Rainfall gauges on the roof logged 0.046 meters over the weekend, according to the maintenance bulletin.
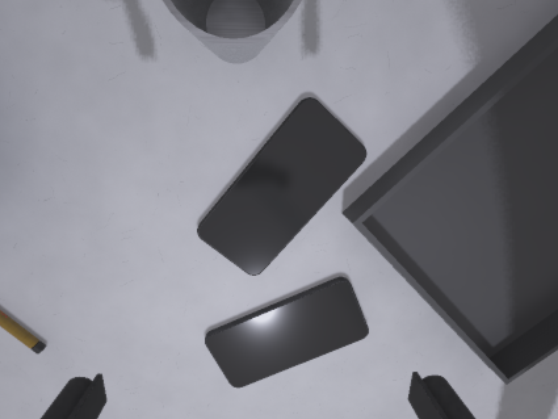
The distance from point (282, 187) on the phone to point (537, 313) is 0.299 meters.
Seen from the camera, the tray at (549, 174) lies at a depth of 0.299 meters.
